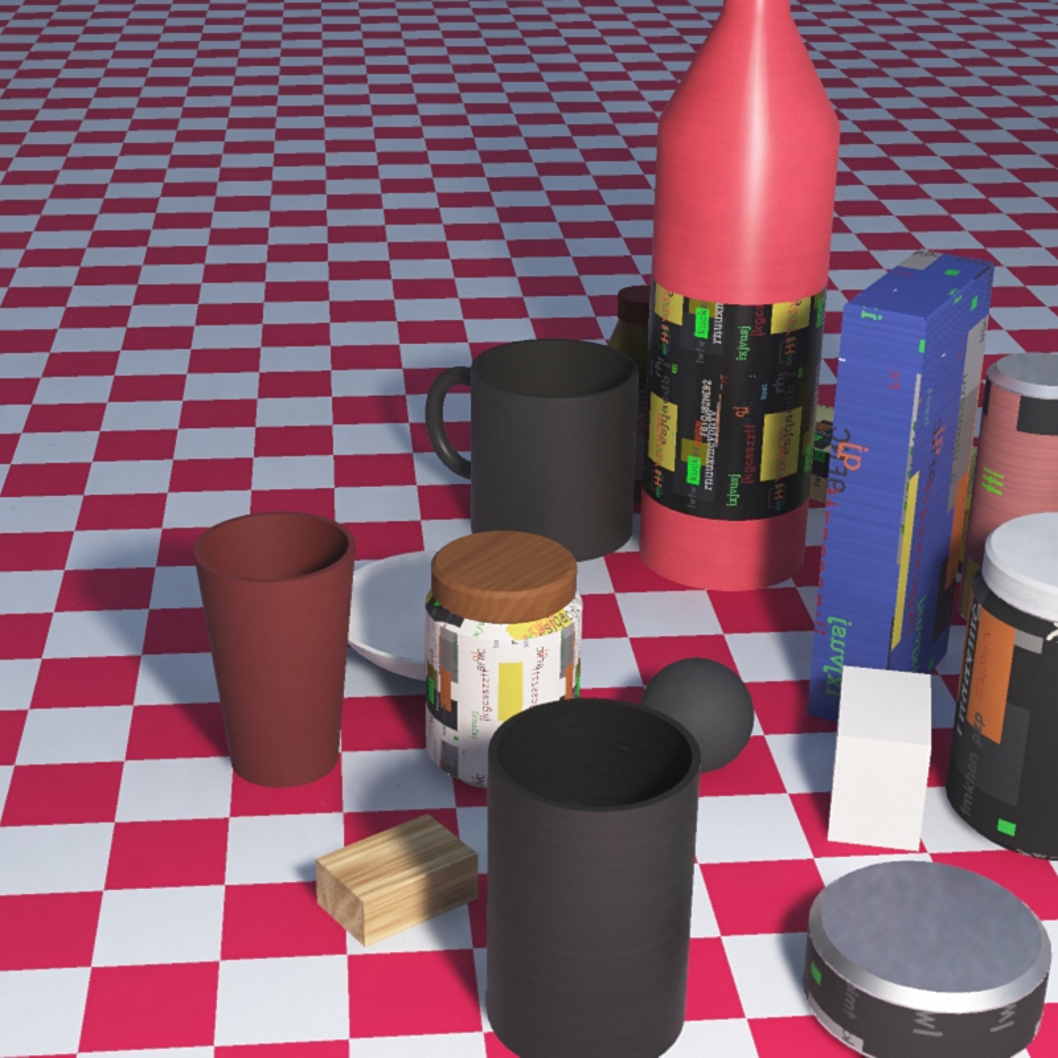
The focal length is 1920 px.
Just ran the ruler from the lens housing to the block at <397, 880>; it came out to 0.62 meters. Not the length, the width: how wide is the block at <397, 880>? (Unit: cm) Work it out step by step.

Depth = 62.0 cm (given)
Edge pixels: (378, 833), (417, 924)
Size in pixels = sqrt((417 - 378)^2 + (924 - 833)^2) = 99 px
True size = depth * size in pixels / focal length = 62.0 * 99 / 1920 = 3.2 cm
